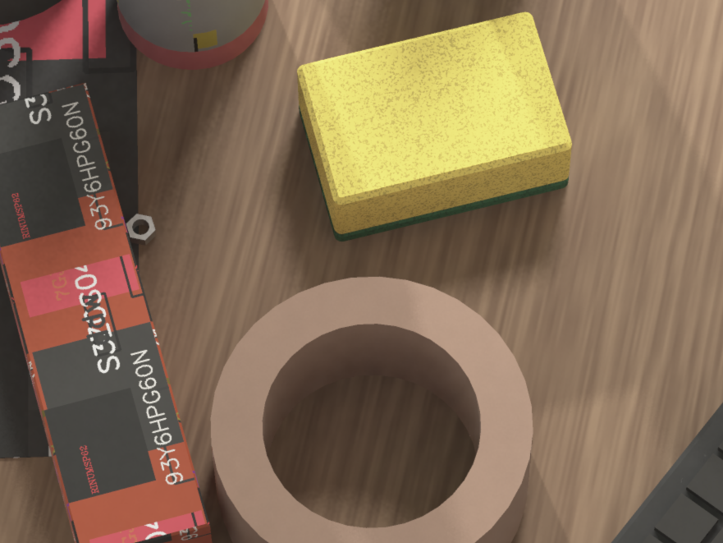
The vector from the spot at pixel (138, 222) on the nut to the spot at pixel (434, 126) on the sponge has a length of 0.12 m.
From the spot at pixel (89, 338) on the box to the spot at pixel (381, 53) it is 0.15 m.
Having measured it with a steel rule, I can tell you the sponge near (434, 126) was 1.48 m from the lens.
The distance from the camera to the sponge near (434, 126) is 1.48 m.
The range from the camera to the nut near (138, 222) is 1.5 m.
